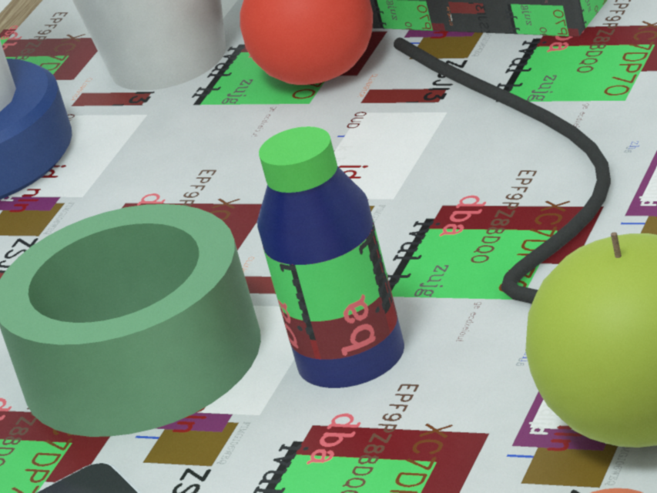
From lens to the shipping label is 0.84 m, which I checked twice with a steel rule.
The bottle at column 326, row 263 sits 1.056 m from the camera.
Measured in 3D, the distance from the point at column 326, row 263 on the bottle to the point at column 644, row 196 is 0.181 m.
